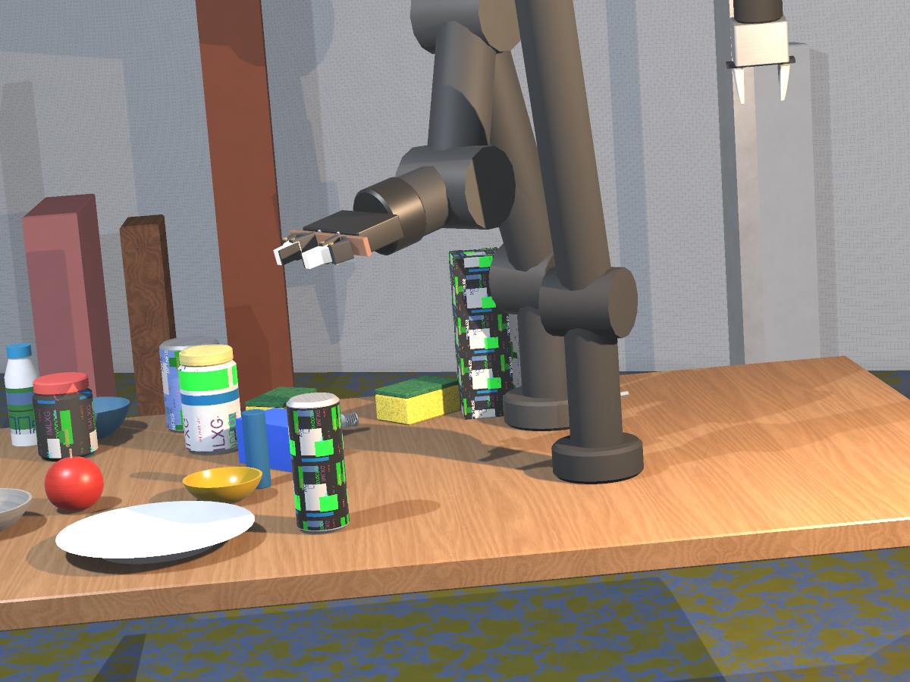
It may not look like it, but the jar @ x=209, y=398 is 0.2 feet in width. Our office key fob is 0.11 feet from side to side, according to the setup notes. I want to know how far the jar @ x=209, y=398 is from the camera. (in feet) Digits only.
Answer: 6.7
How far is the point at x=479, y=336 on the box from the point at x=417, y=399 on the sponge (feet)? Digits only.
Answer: 0.3
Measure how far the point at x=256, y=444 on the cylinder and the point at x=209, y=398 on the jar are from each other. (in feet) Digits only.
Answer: 0.5
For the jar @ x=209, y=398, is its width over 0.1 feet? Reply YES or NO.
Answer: YES
